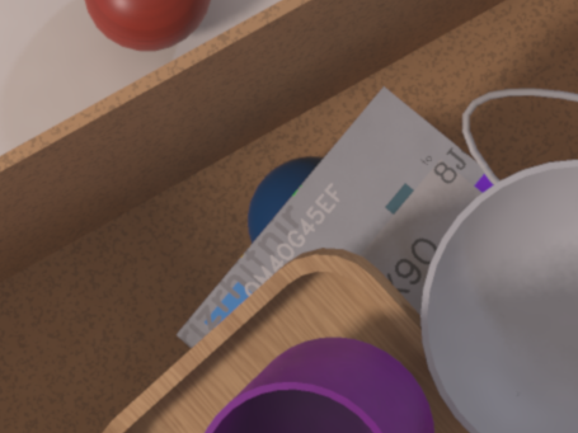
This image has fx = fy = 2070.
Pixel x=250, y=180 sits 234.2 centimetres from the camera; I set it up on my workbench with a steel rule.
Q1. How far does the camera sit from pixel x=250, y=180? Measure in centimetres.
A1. 234.2 centimetres

